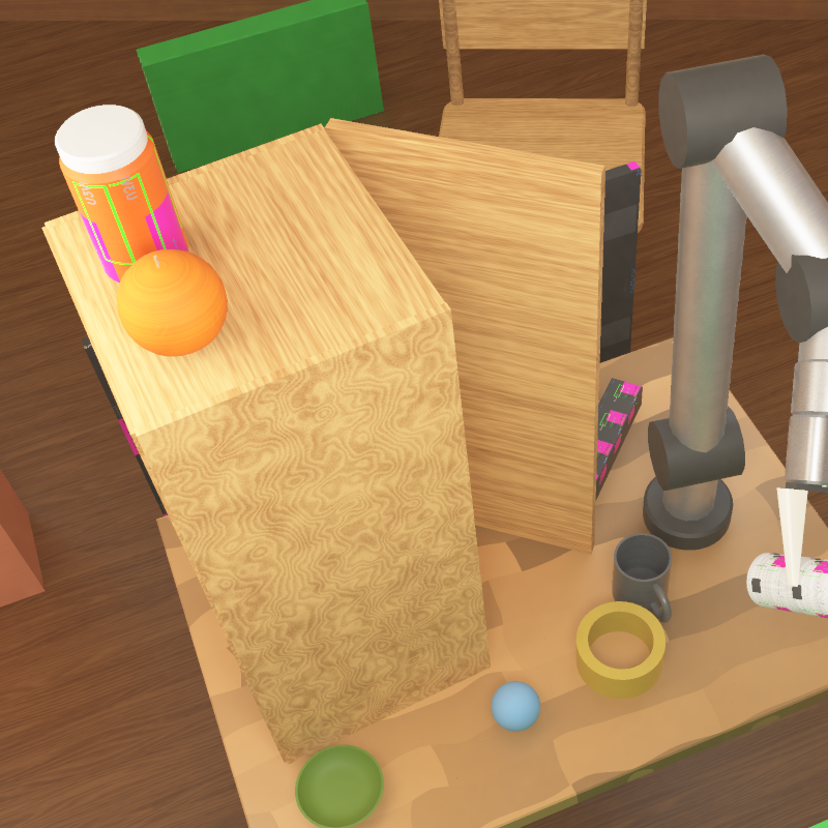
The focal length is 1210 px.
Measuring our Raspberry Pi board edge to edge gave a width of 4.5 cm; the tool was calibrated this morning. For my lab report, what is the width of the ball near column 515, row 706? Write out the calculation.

Distance ≈ 136.4 cm
Edge pixels: (491, 706), (539, 706)
Size in pixels = 539 - 491 = 48 px
Actual size = distance × size in pixels / focal length = 136.4 × 48 / 1210 = 5.4 cm
